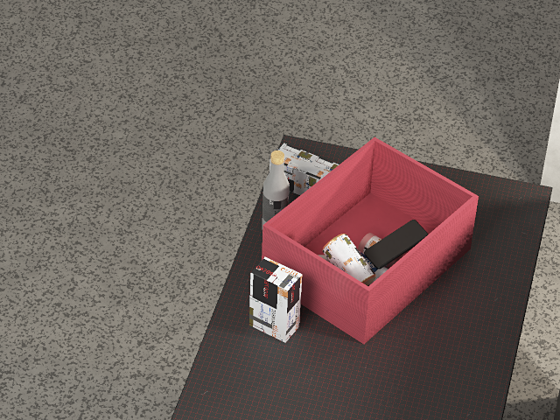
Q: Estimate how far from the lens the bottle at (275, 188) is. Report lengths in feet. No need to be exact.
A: The distance between the lens and the bottle at (275, 188) is 13 feet.
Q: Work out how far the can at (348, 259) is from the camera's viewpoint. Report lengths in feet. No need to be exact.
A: The camera depth at the can at (348, 259) is 13 feet.
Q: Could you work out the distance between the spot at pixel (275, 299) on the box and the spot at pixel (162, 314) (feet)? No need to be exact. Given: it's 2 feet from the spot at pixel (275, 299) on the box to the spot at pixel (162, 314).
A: The segment joining the spot at pixel (275, 299) on the box and the spot at pixel (162, 314) has a length of 2 feet.
